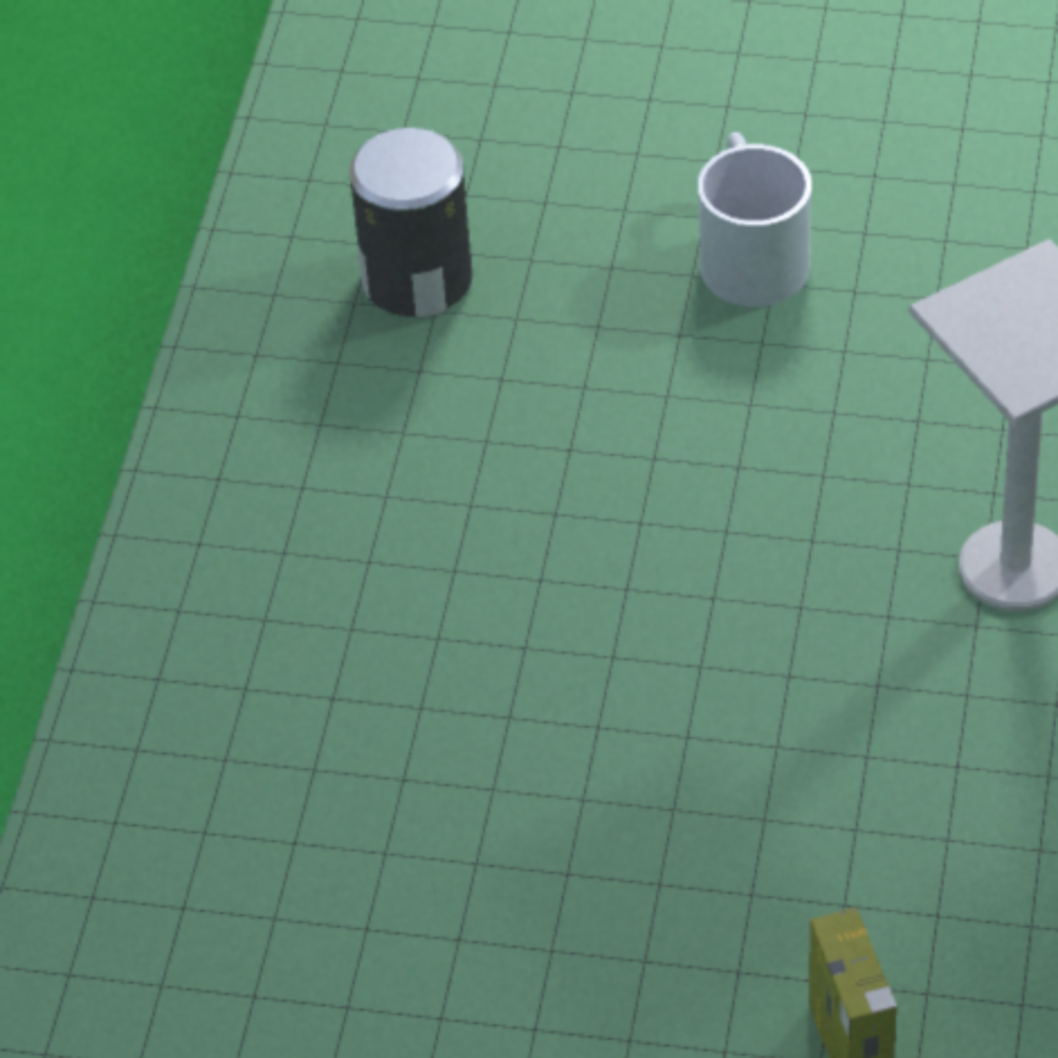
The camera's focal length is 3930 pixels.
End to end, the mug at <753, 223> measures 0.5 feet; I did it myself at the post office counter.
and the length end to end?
0.5 feet

